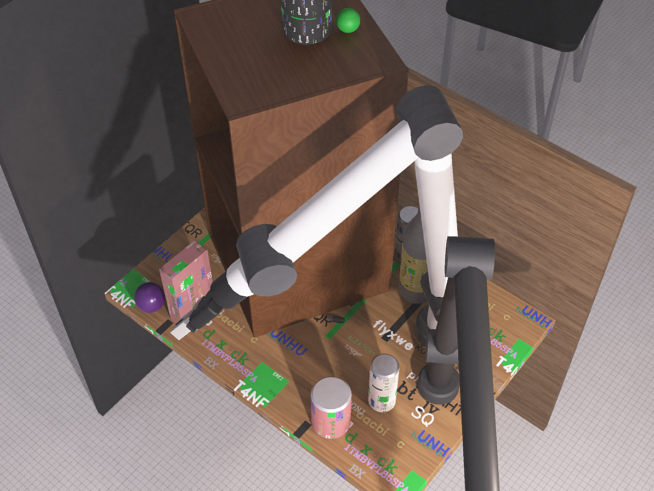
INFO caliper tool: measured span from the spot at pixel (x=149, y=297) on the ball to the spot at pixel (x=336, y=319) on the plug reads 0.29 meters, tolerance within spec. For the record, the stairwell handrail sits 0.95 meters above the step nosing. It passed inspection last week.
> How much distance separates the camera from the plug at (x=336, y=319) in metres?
1.5 meters
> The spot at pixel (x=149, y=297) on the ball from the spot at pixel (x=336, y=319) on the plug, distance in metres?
0.29 meters
